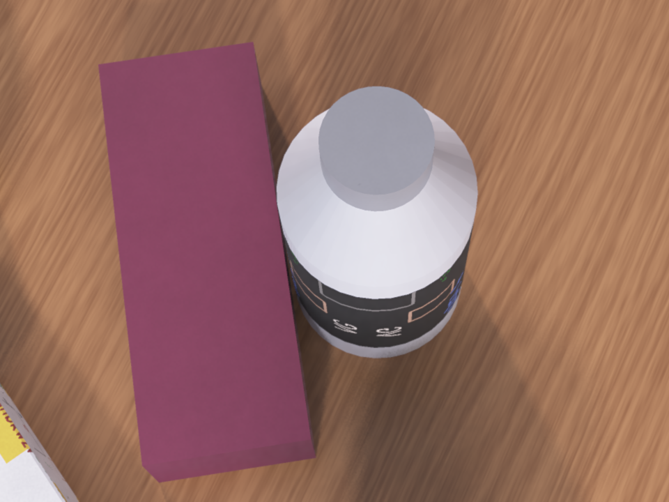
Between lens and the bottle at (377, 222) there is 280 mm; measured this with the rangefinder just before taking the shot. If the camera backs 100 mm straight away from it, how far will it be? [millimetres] 380 mm.
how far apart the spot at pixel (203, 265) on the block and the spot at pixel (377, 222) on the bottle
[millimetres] 66 mm.
